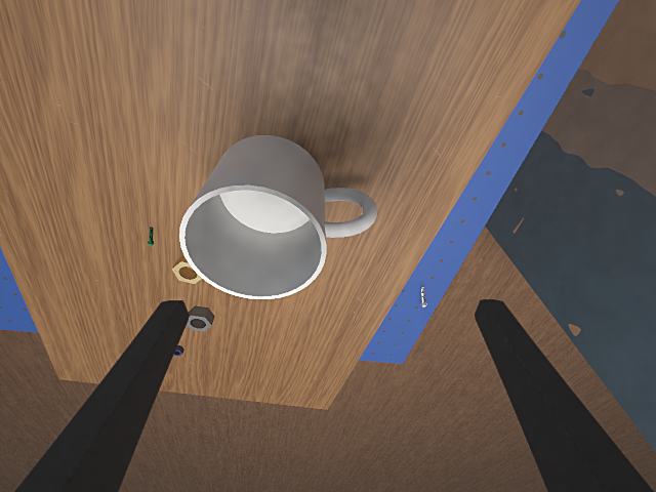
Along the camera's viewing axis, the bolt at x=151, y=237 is 0.28 metres out.
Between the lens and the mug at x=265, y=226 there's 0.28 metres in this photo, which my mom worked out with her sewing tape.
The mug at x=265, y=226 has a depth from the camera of 0.28 metres.
